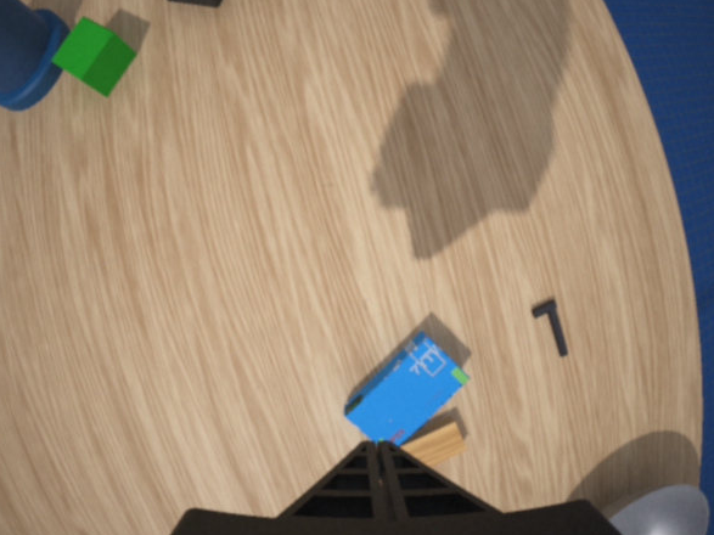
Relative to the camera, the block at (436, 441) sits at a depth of 25 cm.
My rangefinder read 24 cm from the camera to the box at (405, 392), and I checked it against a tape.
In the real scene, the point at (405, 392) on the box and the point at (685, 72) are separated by 176 cm, point to point.
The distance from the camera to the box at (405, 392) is 24 cm.
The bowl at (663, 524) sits 25.7 cm from the camera.
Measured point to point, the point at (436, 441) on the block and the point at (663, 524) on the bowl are 26 cm apart.
